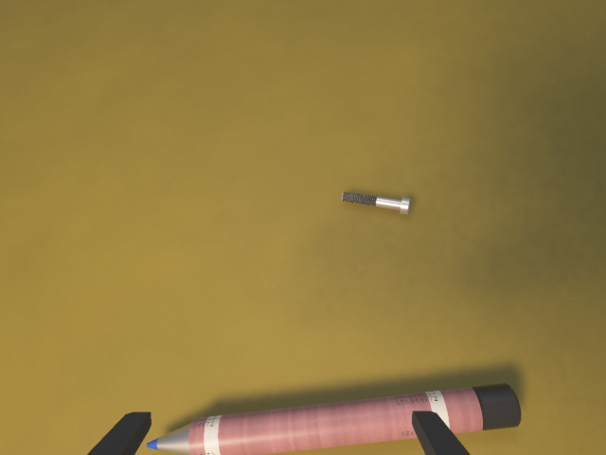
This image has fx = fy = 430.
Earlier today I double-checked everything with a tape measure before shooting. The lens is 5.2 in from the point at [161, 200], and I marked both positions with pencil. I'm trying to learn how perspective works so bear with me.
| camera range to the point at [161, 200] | 5.2 in |
